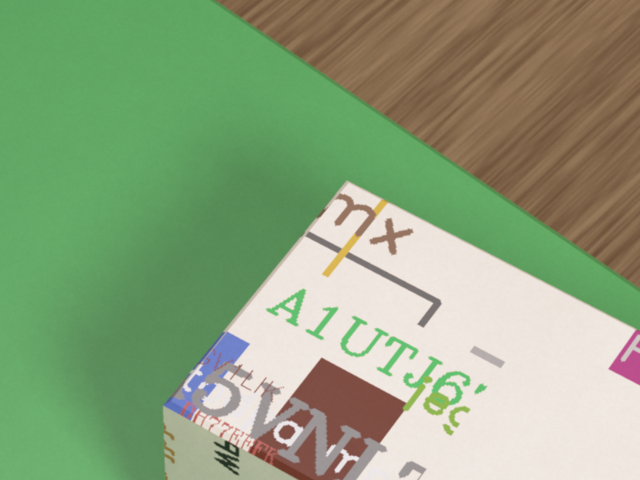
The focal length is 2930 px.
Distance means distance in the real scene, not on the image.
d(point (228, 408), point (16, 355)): 7 cm.
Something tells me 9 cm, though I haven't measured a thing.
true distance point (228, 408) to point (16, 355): 7 cm.
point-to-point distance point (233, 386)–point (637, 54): 99 cm.
